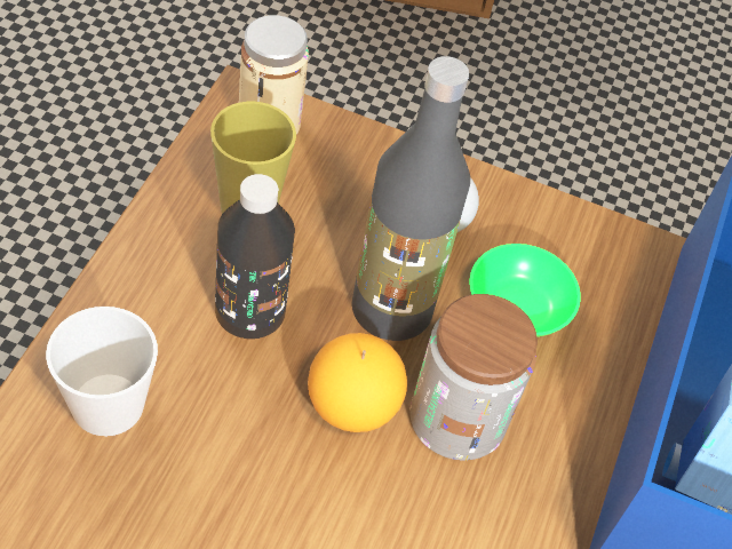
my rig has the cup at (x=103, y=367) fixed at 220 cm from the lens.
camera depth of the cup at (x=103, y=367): 220 cm
